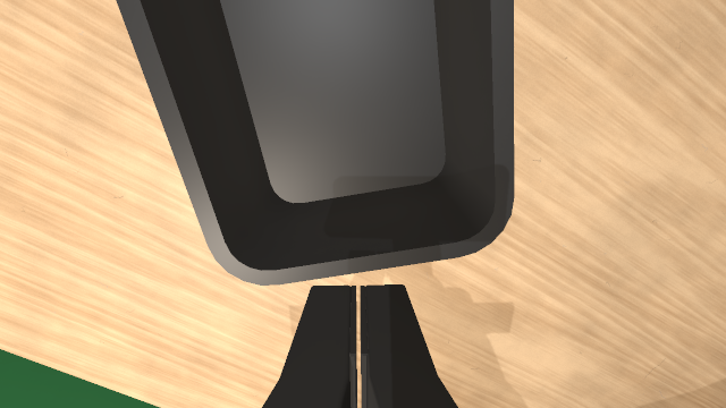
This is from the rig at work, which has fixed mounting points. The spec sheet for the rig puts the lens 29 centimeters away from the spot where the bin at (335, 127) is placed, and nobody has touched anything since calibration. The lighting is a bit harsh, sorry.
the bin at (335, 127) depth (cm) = 29
